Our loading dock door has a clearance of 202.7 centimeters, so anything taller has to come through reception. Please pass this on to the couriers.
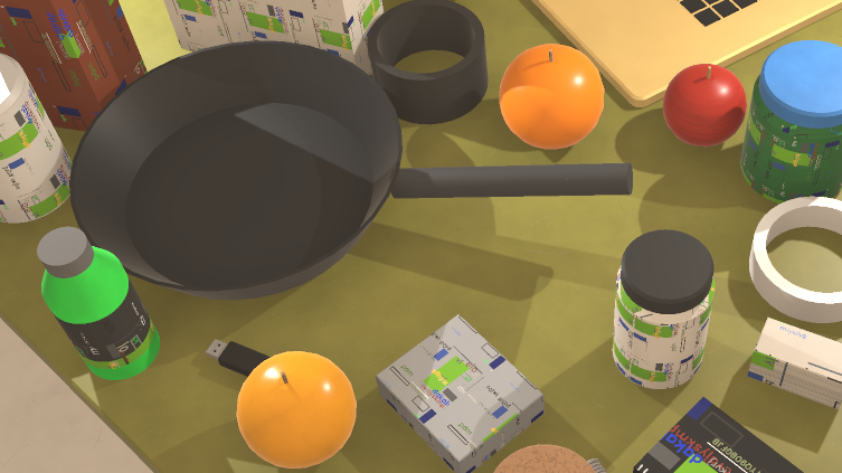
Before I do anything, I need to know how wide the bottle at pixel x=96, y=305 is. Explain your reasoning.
Distance from the camera: about 74.0 cm
Edges: (59, 322), (130, 282)
Apparent size = sqrt((130 - 59)^2 + (322 - 282)^2) = 81 px
Focal length: about 1170 px
Physical size = distance from the camera * apparent size / focal length = 74.0 * 81 / 1170 = 5.1 cm
